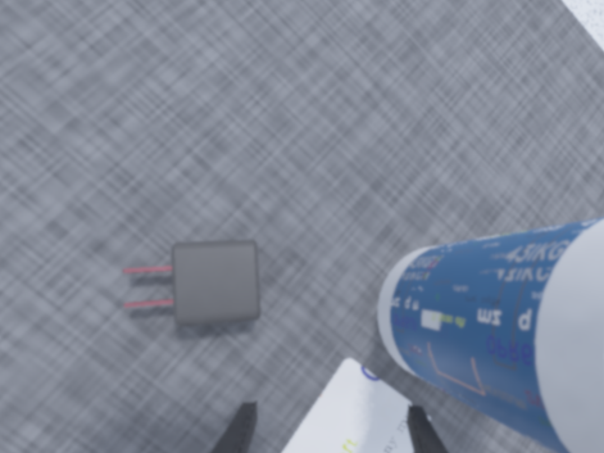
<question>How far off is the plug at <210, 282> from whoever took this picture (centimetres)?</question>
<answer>13.5 cm</answer>
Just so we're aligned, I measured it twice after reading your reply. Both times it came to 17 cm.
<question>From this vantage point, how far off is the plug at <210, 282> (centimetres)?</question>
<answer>17 cm</answer>
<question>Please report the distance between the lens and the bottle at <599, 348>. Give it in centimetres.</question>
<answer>7.4 cm</answer>
